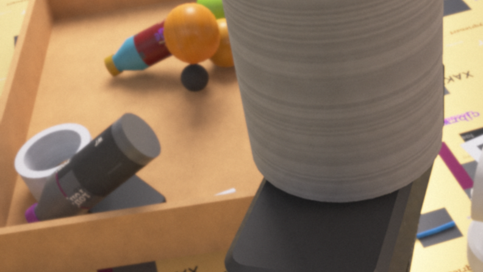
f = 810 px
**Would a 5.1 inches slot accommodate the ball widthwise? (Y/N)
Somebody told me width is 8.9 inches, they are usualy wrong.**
Y.

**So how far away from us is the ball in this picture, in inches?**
Roughly 44.1 inches.

